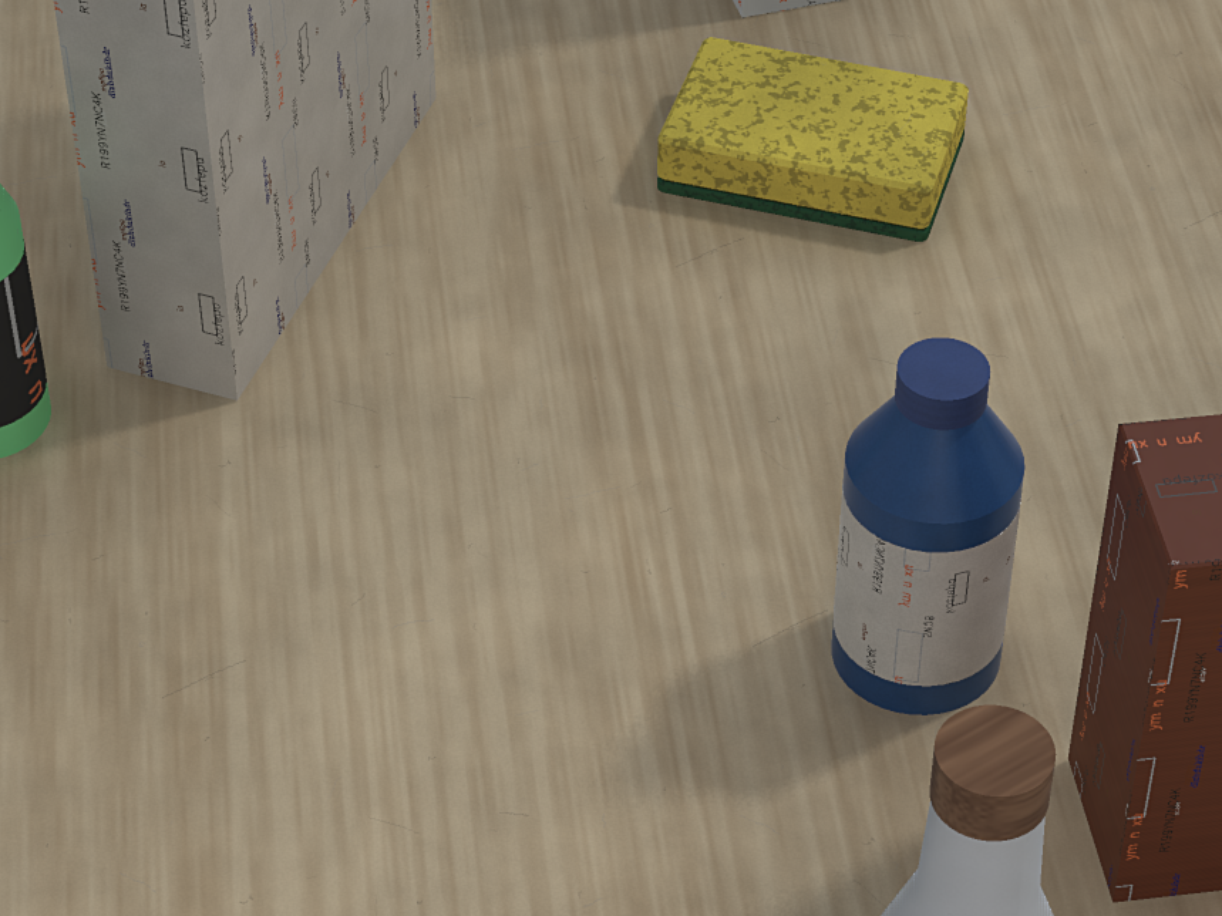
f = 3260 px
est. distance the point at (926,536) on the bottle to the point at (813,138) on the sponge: 28.9 centimetres
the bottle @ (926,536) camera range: 106 centimetres
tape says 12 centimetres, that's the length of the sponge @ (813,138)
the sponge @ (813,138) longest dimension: 12 centimetres
